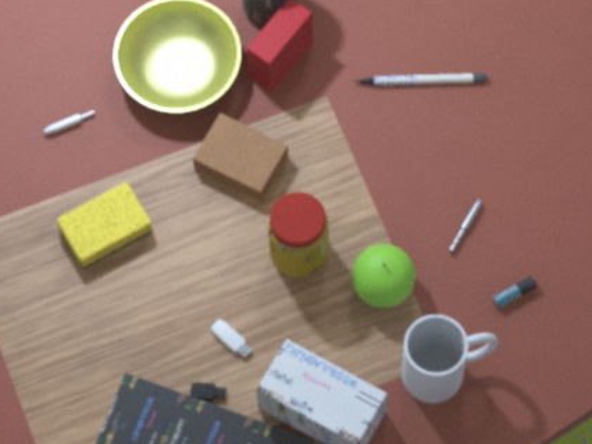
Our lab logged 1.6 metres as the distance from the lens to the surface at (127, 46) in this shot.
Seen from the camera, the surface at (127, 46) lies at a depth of 1.6 metres.
